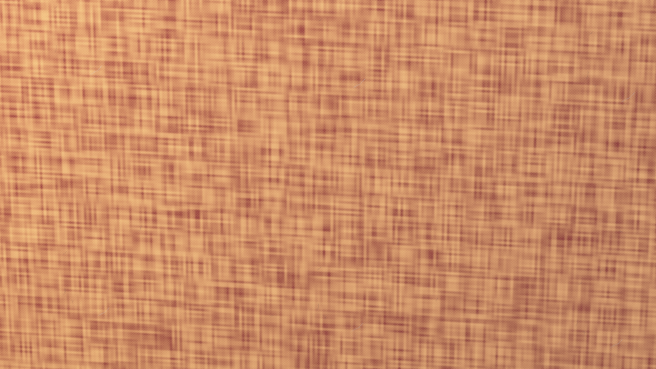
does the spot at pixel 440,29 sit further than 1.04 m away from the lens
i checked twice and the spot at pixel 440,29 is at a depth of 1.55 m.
yes
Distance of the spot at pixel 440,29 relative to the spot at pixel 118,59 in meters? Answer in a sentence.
I get 0.21 m.
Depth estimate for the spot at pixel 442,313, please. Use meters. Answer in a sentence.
It's 1.62 m away.
